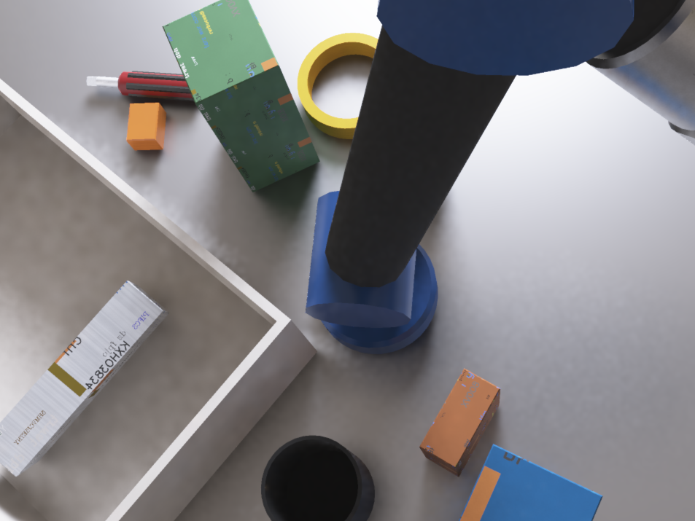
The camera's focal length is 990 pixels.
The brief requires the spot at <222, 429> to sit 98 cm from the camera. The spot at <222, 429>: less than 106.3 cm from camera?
yep
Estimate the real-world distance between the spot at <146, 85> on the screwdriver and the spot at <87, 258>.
Somewhere around 16.8 cm.
